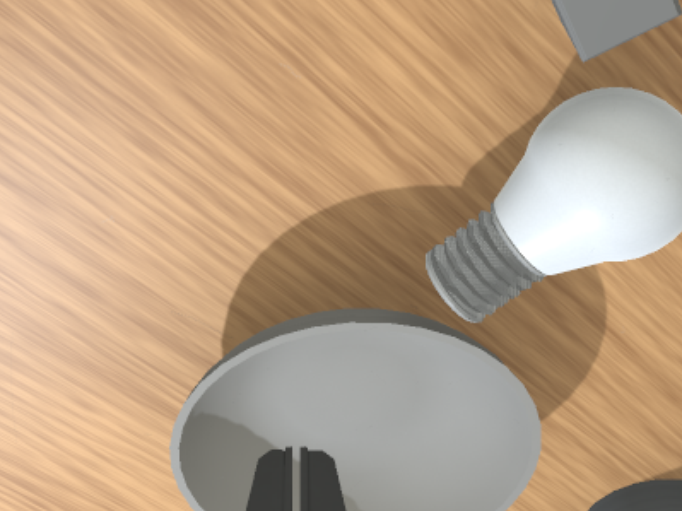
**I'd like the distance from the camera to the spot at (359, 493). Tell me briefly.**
Looks like 358 millimeters.

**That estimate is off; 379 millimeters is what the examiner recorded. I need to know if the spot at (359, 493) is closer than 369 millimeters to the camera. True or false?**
False

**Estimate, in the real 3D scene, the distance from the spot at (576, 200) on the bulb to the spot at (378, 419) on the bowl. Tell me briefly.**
I get 141 millimeters.

